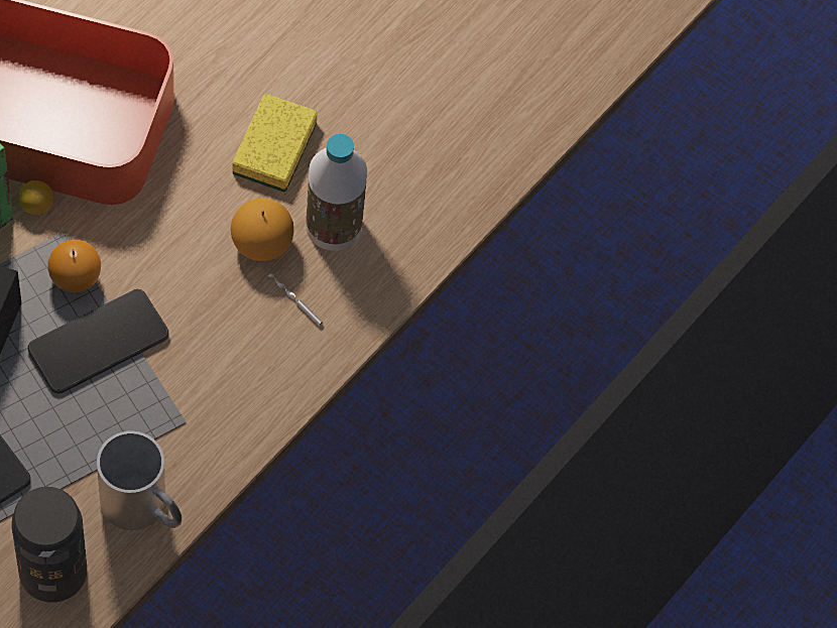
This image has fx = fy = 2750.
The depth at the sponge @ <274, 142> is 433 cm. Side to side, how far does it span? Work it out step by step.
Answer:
Depth = 433.0 cm (given)
Edges: (247, 130), (302, 154)
Apparent size = √((302 - 247)² + (154 - 130)²) = 60 px
Actual size = depth × apparent size / focal length = 433.0 × 60 / 2750 = 9.4 cm
